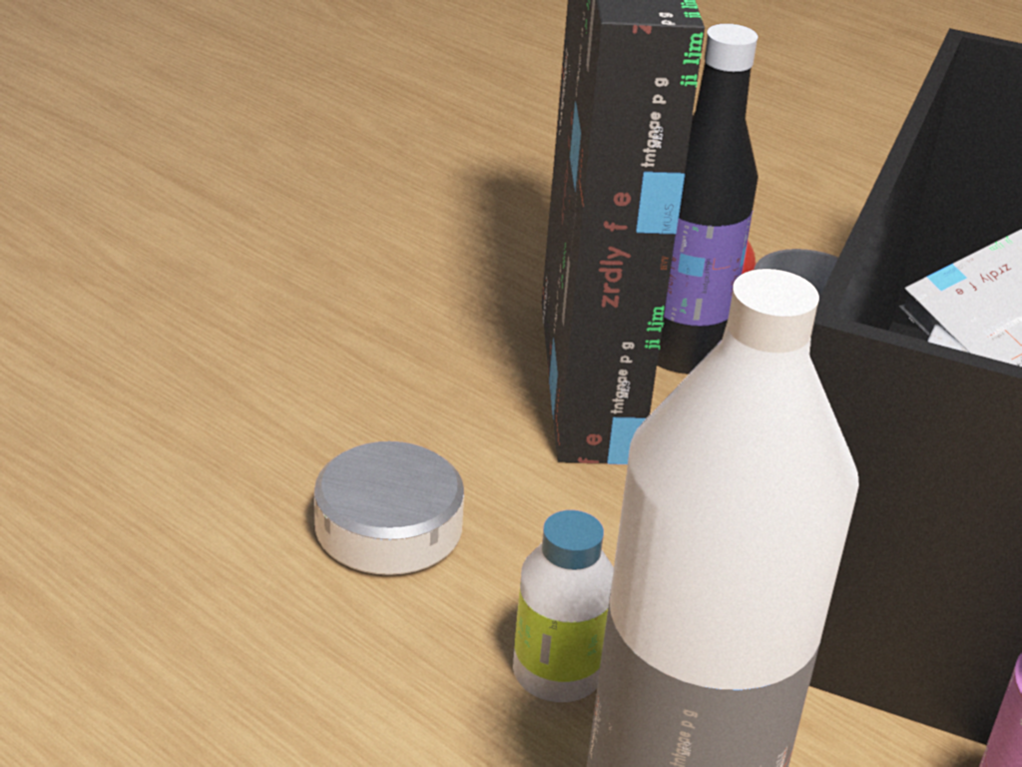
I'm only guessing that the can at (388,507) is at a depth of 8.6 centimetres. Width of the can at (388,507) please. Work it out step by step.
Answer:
Distance: about 87.0 cm
Edges: (314, 508), (462, 508)
Apparent span = 462 - 314 = 148 px
Focal length: about 1550 px
True span = distance * apparent span / focal length = 87.0 * 148 / 1550 = 8.3 cm
